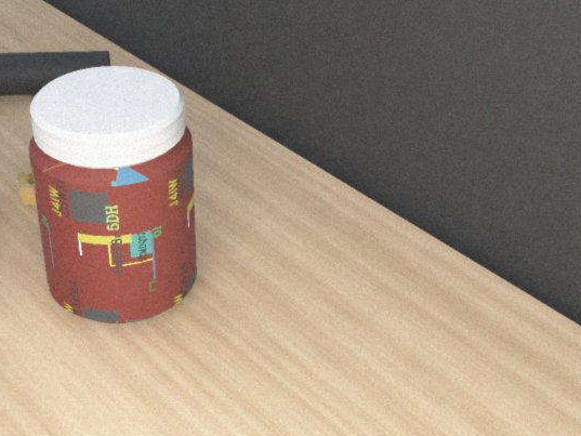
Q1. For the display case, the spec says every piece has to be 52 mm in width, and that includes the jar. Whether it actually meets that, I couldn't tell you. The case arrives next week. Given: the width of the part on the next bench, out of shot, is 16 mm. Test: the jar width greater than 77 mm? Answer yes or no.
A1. No.

